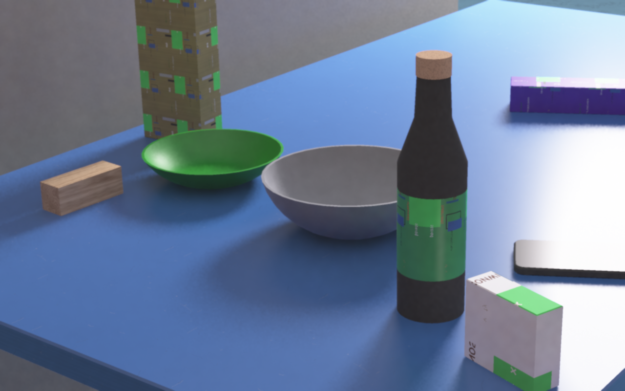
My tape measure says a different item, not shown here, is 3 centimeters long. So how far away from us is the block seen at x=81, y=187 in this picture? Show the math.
Real size ≈ 9.3 cm
Opposite edges: (42, 201), (121, 174)
Size in the image = √((121 − 42)² + (201 − 174)²) = 83 px
Focal length ≈ 1230 px
Distance from the camera = focal length × real size / size in the image = 1230 × 9.3 / 83 = 137.8 cm
